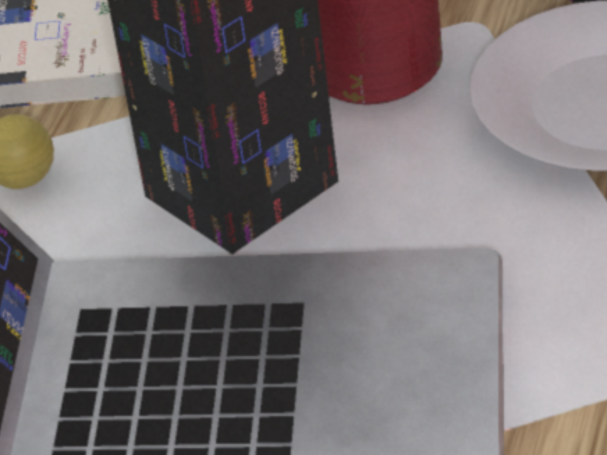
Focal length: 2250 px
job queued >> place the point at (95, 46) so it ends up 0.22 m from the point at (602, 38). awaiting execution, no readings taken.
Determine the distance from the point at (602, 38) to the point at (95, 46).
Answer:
0.281 m
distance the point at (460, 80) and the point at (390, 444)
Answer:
0.284 m
